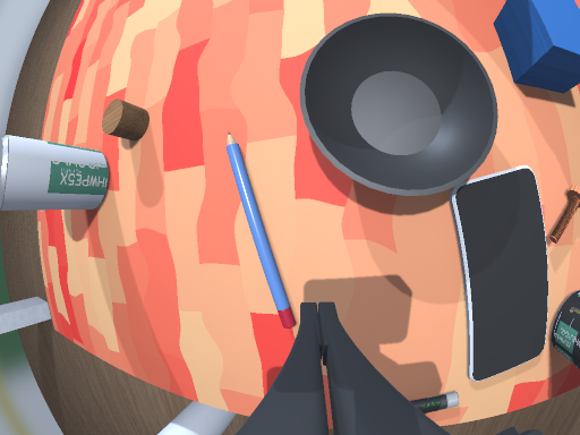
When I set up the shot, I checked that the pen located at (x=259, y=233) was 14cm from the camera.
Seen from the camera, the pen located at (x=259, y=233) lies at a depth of 14cm.
